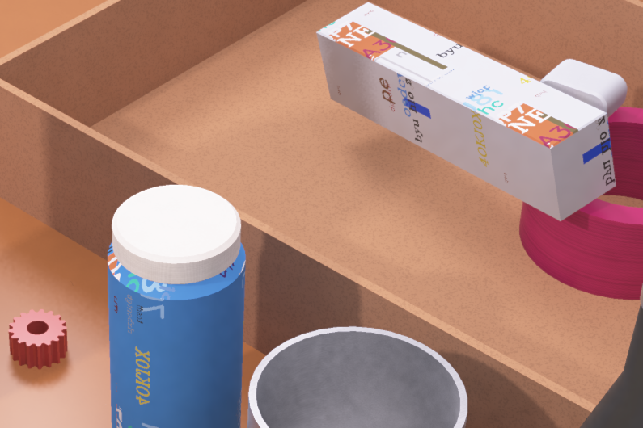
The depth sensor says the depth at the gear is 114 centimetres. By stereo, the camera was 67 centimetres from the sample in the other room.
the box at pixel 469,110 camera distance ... 116 centimetres
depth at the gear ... 114 centimetres
